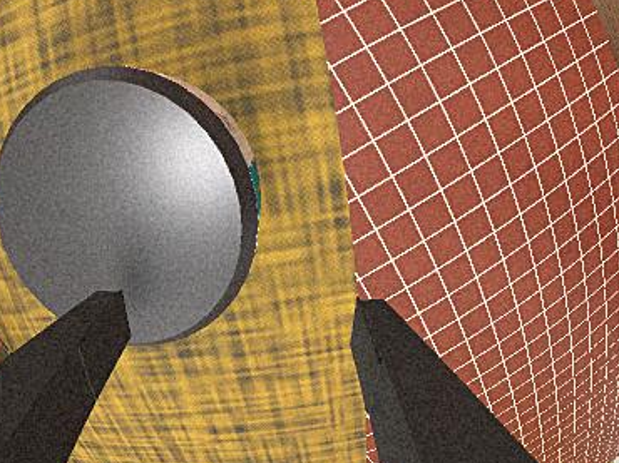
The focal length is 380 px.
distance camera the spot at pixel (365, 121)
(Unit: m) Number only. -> 0.123
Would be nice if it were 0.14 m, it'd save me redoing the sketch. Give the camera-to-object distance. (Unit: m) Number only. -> 0.123
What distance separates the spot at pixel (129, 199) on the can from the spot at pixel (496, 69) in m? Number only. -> 0.132
